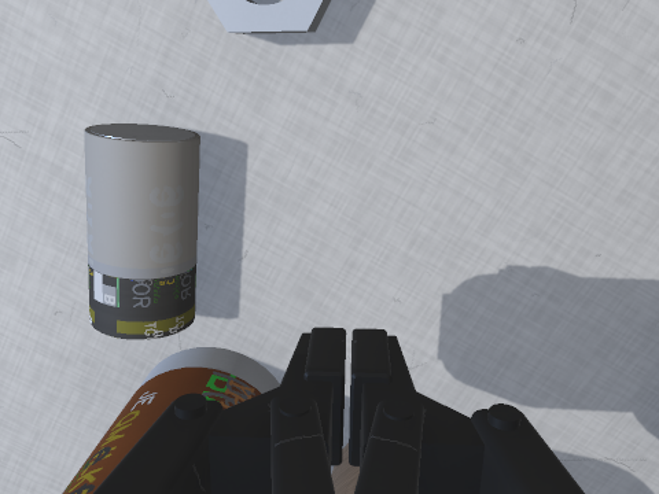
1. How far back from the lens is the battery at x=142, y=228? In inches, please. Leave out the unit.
7
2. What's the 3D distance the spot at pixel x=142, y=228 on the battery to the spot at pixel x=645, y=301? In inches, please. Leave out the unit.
6.5
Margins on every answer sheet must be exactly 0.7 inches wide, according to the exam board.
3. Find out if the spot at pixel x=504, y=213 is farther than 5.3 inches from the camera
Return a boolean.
true
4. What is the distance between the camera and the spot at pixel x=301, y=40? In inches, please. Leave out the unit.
7.4
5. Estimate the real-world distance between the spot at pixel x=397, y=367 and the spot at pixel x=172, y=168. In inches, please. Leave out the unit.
3.9
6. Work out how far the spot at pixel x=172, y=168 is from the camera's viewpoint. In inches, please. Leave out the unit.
6.9
